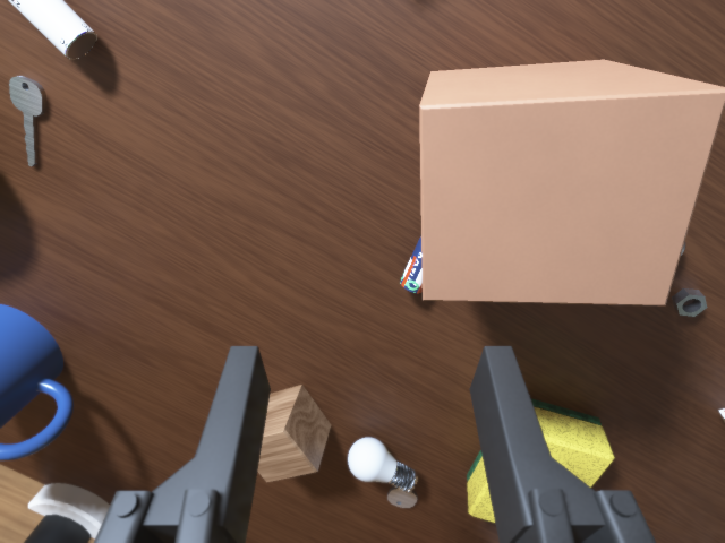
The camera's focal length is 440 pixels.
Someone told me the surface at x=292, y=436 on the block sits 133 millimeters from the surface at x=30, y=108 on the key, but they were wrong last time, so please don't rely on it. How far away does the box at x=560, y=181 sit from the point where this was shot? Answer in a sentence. I'd estimate 122 millimeters.
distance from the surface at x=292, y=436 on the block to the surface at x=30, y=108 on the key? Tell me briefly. About 242 millimeters apart.
